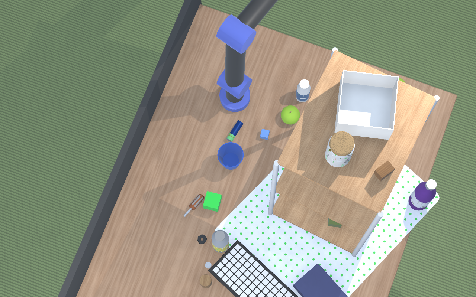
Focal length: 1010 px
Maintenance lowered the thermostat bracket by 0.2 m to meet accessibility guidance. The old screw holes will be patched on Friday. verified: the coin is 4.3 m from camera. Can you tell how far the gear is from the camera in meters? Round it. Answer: 4.3 m
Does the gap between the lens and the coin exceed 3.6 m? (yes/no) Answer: yes
